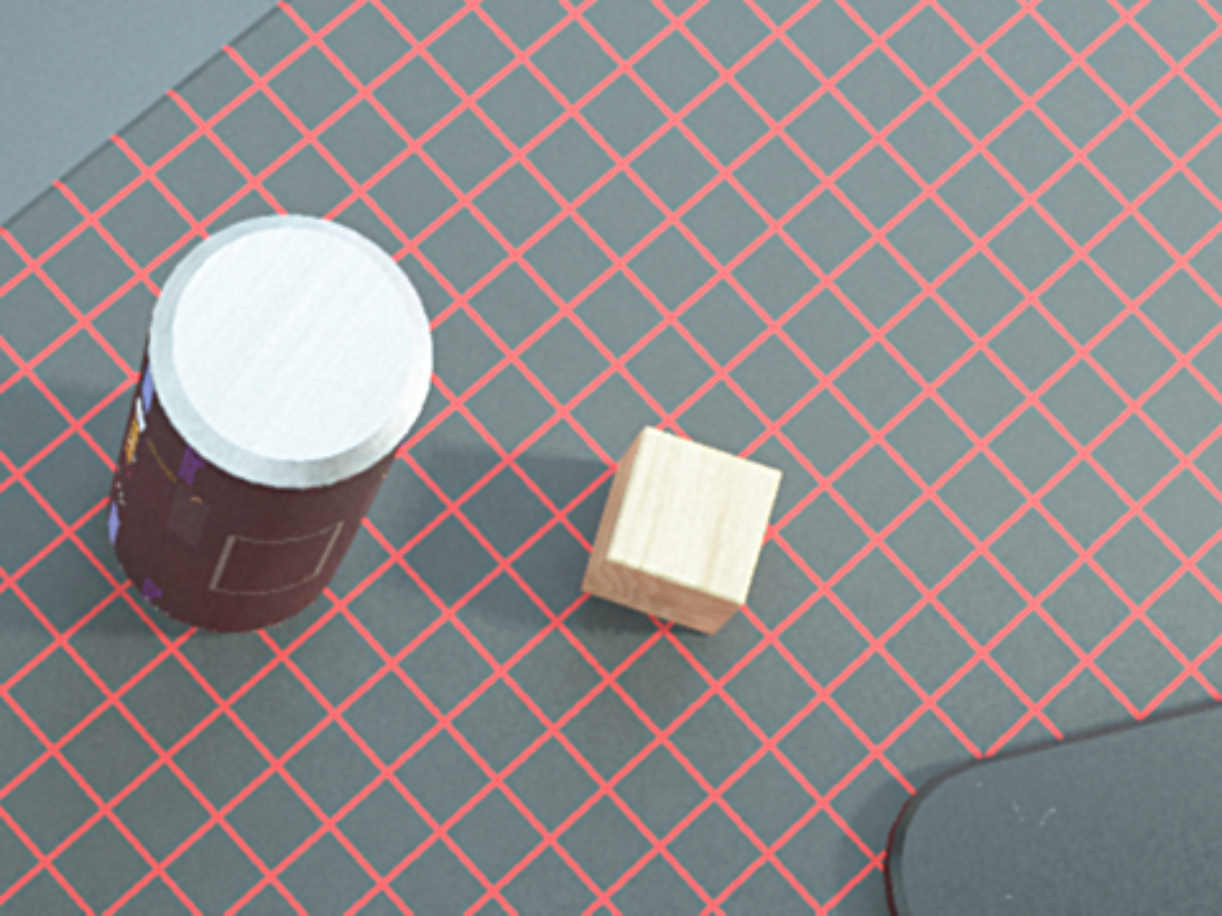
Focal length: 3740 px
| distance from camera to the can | 689 mm |
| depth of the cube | 801 mm |
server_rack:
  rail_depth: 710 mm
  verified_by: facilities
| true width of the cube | 34 mm |
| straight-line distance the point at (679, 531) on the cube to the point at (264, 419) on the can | 144 mm |
